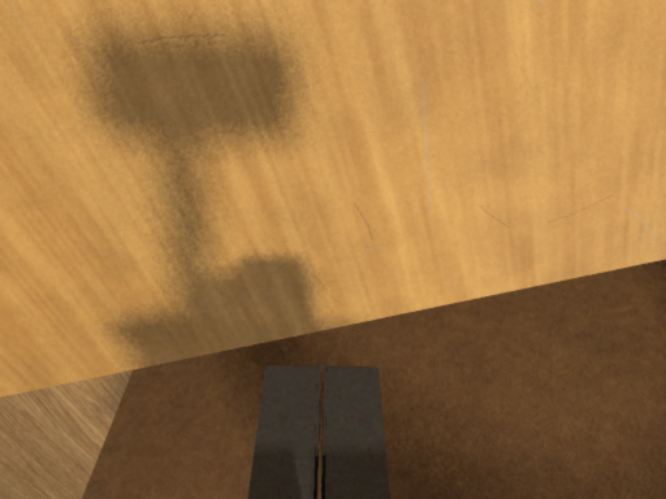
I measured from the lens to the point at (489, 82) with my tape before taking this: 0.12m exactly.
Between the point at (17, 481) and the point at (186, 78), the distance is 1.44m.
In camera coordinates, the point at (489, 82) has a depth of 0.12m.
